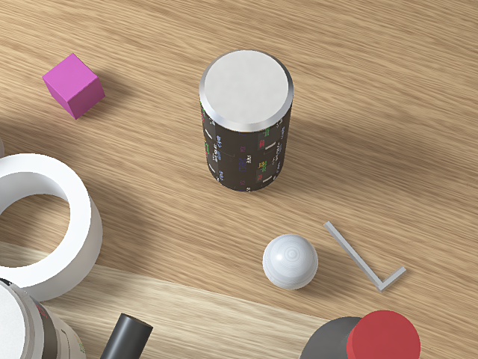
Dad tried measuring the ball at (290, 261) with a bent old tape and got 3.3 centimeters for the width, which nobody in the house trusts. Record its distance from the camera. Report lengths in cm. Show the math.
Real size ≈ 4.1 cm
Endpoints: (263, 261), (317, 261)
Size in the image = 317 − 263 = 54 px
Focal length ≈ 690 px
Depth = focal length × real size / size in the image = 690 × 4.1 / 54 = 52.4 cm
